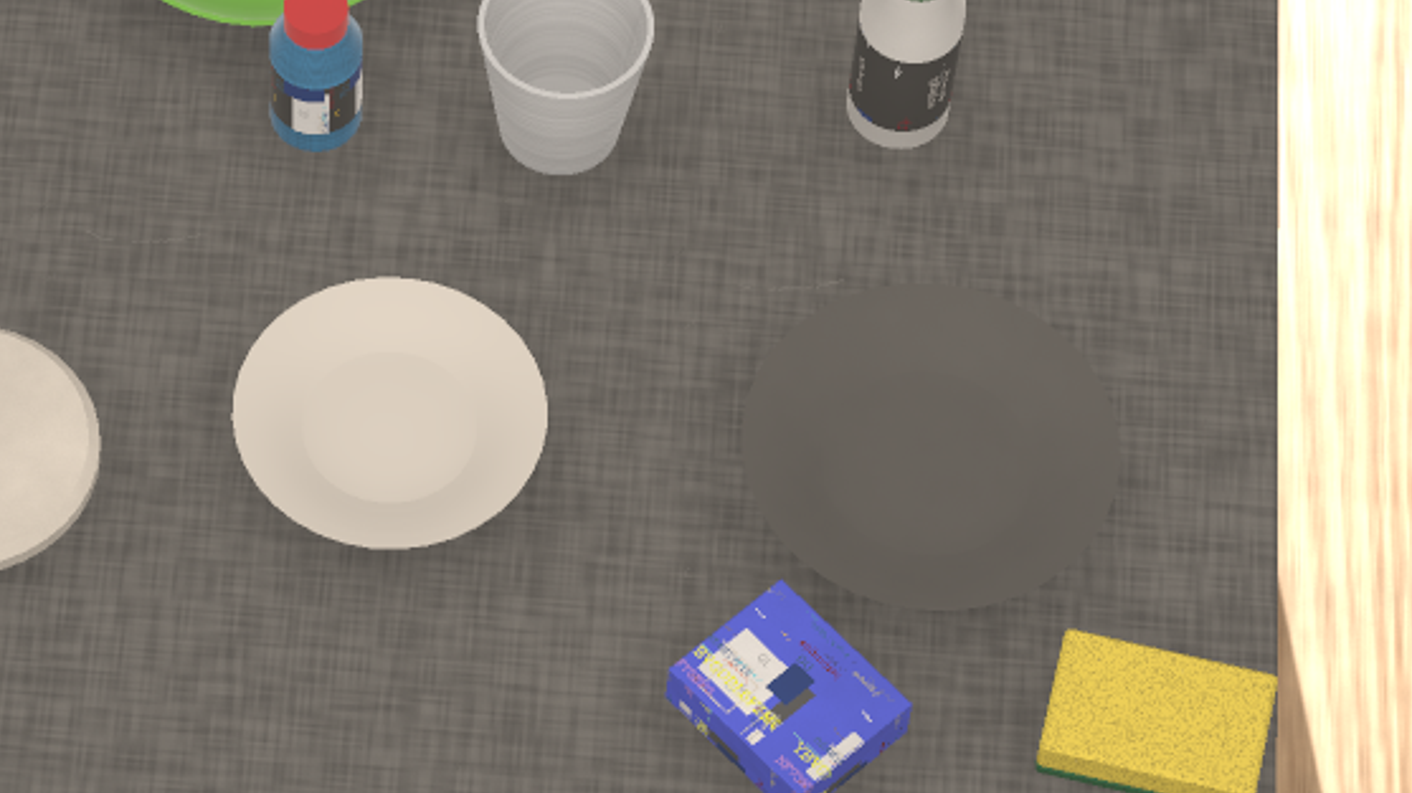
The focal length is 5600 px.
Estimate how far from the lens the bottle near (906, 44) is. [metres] 2.59
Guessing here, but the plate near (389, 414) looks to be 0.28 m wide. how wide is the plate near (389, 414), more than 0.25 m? No
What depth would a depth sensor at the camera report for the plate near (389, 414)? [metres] 2.58
